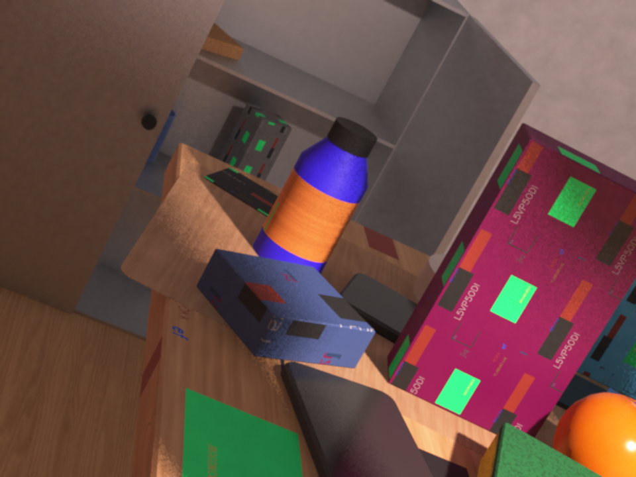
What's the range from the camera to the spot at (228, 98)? 269.9 centimeters, roughly.
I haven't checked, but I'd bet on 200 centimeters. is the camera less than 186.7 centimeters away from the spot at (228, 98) No.
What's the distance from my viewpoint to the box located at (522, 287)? 78.1 centimeters.
